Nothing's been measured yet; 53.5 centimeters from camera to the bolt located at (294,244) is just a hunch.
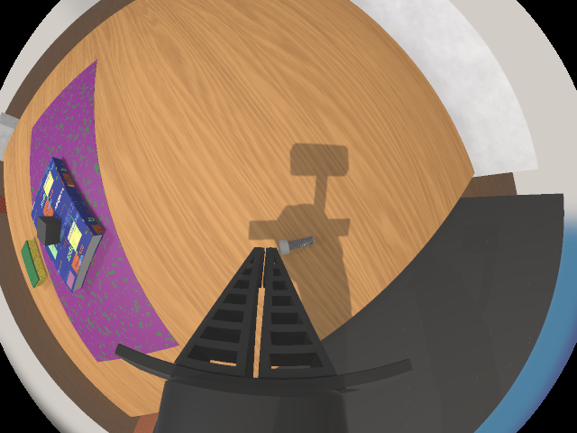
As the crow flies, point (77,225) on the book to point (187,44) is 35 centimeters.
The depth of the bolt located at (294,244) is 24.4 centimeters.
